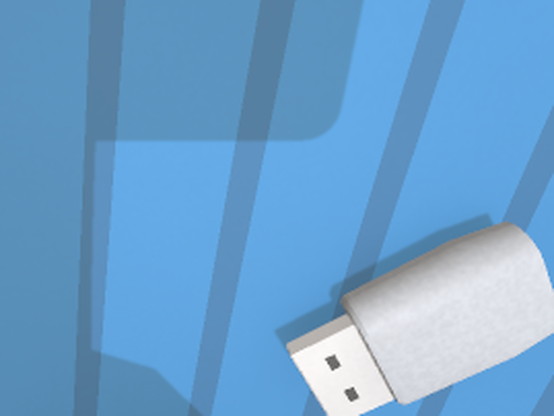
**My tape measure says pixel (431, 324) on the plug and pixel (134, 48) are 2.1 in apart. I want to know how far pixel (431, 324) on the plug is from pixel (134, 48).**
2.1 in

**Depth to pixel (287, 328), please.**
Around 3.1 in

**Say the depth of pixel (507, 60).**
Around 2.9 in

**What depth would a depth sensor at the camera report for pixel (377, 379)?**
Around 3 in

